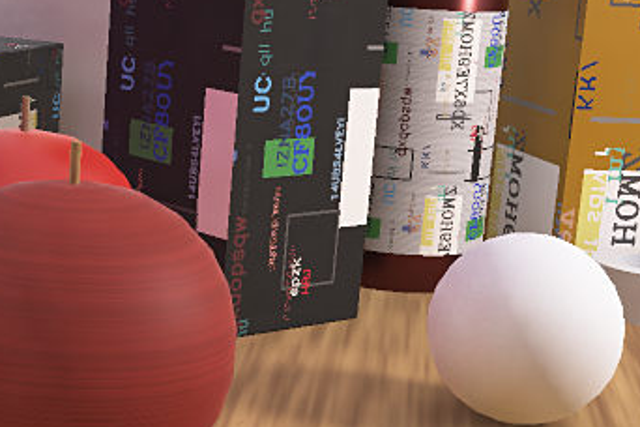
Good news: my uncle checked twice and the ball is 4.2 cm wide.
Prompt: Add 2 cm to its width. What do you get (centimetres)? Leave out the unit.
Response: 6.2

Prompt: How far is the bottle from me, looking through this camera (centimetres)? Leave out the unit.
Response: 47.8

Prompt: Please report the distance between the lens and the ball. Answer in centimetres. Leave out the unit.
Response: 35.1

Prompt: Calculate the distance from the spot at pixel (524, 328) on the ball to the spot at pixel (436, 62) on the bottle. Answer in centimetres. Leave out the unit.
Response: 14.5

